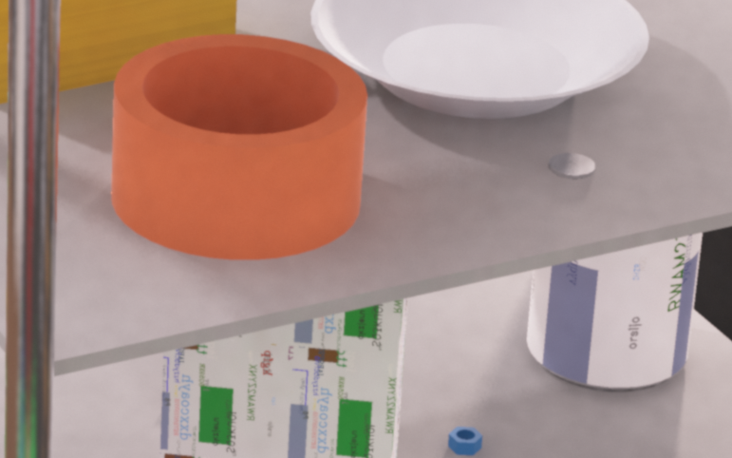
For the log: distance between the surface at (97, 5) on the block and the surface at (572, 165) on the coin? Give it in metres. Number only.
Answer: 0.21
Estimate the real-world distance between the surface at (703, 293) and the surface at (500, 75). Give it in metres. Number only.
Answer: 0.84
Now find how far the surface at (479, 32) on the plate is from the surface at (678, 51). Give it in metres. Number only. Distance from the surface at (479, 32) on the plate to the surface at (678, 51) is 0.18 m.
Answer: 0.18
